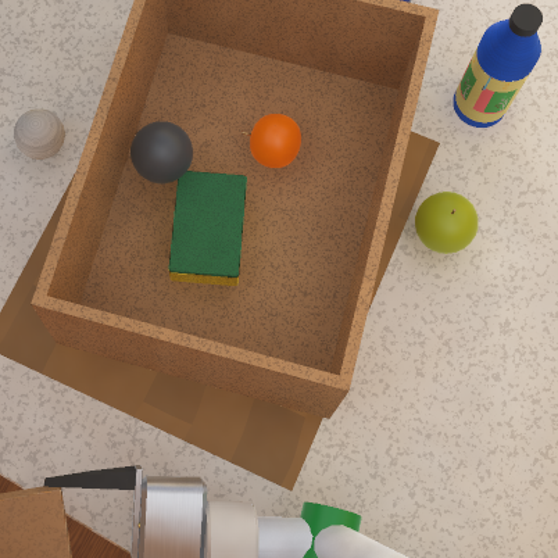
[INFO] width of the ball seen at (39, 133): 5 centimeters
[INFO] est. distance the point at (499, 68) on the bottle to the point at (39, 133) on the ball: 49 centimeters
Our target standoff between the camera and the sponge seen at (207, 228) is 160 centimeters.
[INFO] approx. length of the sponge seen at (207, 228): 12 centimeters
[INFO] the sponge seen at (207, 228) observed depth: 114 centimeters
